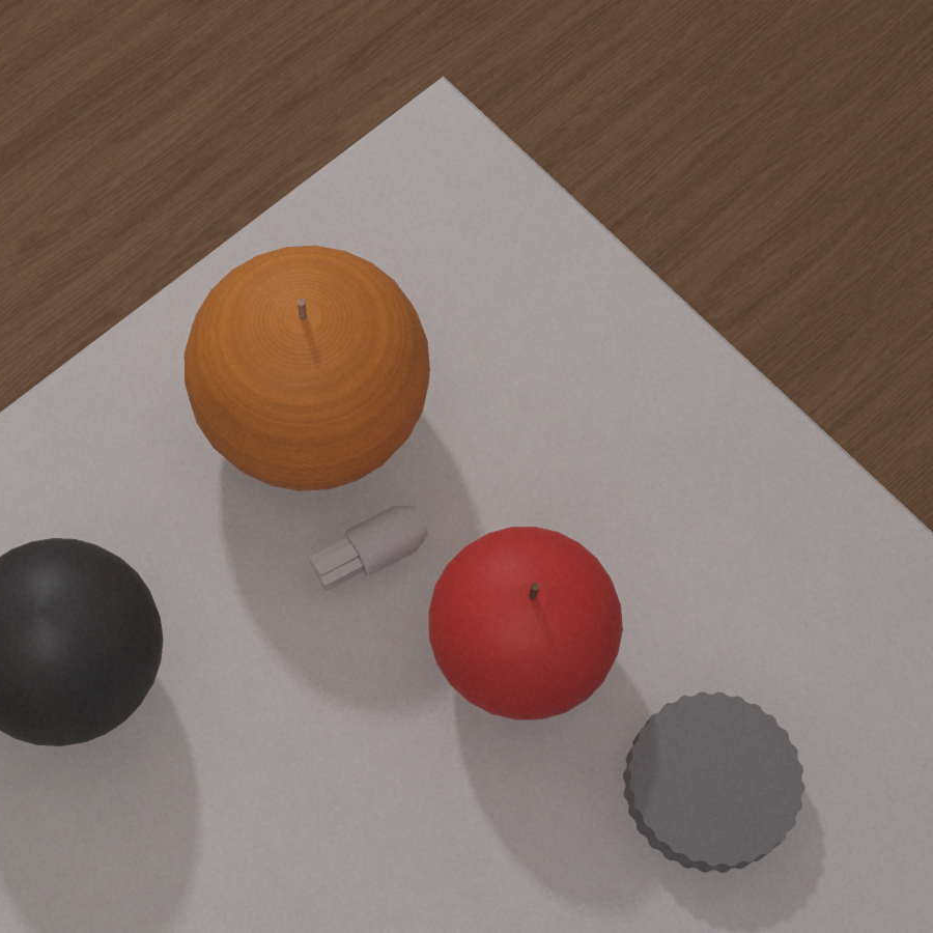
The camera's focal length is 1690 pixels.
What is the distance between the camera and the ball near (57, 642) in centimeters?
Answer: 51.1 centimetres.
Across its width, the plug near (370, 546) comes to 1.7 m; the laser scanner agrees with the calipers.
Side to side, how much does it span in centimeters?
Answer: I think there's been a mix-up: it looks like 1.7 centimetres, not 1.7 m.
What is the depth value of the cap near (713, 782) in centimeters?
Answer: 54.4 centimetres.
